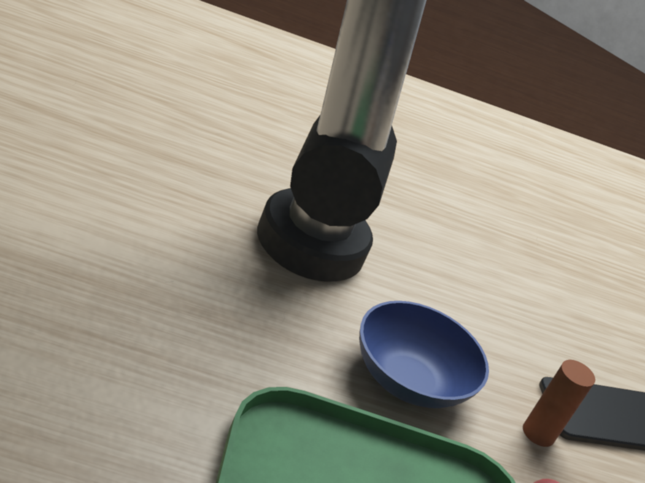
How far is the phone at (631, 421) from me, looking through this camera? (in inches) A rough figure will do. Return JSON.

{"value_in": 42}

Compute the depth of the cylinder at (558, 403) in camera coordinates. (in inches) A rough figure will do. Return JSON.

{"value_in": 39}

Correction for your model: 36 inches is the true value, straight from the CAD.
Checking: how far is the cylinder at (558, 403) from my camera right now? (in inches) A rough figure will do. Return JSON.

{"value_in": 36}

